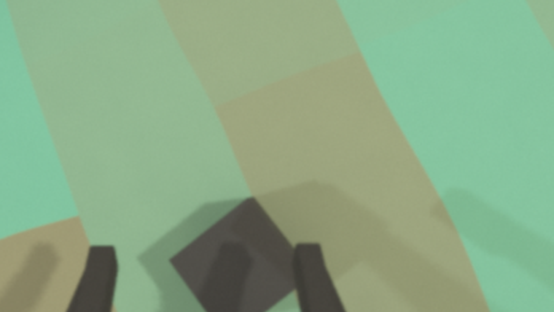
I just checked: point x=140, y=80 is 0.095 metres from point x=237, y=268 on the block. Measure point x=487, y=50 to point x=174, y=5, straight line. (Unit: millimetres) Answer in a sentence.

I get 133 millimetres.

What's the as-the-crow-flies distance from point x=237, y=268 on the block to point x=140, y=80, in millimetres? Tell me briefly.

Straight line: 95 millimetres.

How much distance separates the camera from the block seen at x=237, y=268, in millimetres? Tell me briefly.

169 millimetres from the camera.

